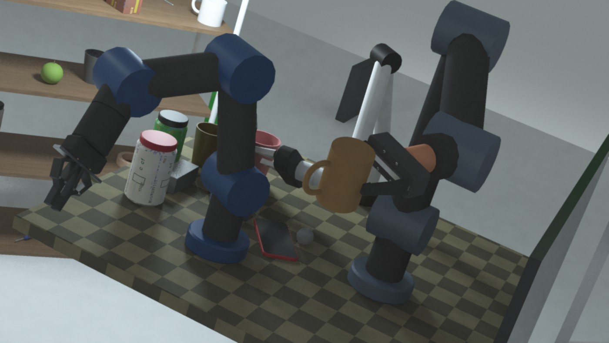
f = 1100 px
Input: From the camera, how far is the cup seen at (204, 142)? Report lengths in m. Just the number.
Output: 2.5
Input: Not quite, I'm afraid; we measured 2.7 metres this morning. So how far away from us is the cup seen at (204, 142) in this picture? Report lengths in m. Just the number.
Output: 2.7
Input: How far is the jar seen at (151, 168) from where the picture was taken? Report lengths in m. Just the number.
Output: 2.41
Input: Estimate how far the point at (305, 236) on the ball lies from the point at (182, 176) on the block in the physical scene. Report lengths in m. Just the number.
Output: 0.32
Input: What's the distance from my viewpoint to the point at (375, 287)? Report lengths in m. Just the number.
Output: 2.34
